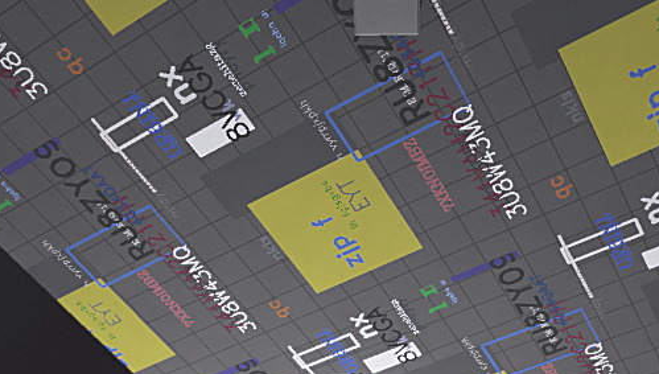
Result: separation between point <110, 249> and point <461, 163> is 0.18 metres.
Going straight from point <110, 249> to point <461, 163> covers 0.18 metres.
